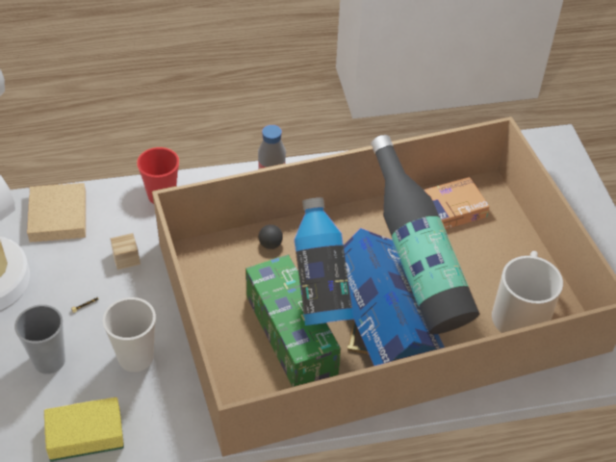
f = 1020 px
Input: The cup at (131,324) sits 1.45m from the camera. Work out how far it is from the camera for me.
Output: 1.45m
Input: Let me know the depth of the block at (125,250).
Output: about 1.55m
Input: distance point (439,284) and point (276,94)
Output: about 1.91m
